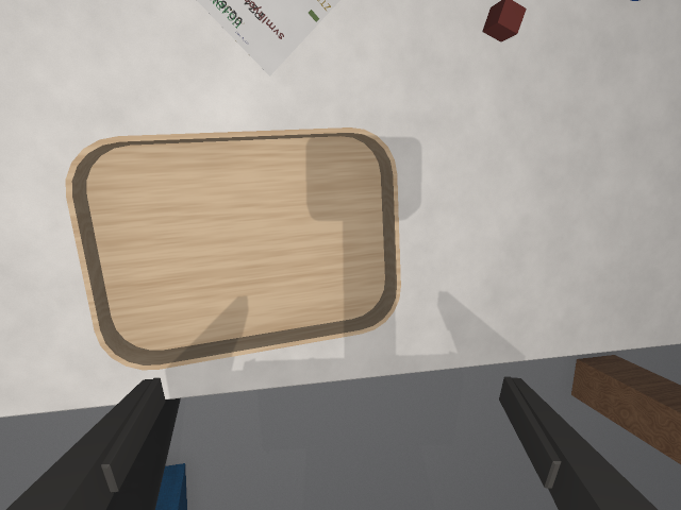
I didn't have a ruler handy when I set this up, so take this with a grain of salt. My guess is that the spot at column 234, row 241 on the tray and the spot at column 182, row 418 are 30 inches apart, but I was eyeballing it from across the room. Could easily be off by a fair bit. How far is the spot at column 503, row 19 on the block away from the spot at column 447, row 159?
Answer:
~5.8 inches
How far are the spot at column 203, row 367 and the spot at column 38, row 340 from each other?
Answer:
~5.9 inches
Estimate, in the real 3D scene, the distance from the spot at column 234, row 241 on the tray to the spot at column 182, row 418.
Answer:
~42.4 inches
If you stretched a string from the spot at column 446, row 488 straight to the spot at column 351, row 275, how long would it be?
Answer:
~60.5 inches
